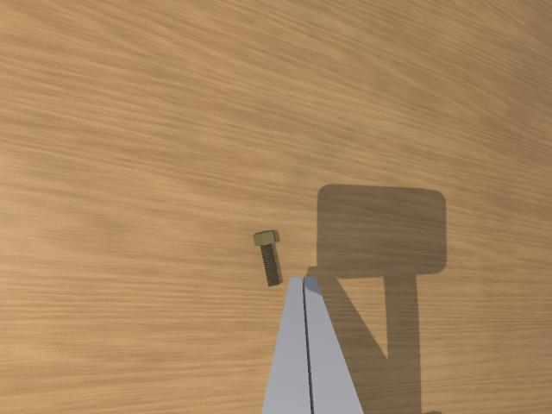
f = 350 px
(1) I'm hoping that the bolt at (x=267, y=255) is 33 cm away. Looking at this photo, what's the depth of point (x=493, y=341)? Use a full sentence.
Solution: The depth of point (x=493, y=341) is 23 cm.
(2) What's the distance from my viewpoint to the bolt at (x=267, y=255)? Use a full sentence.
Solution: The distance from the camera to the bolt at (x=267, y=255) is 16 cm.
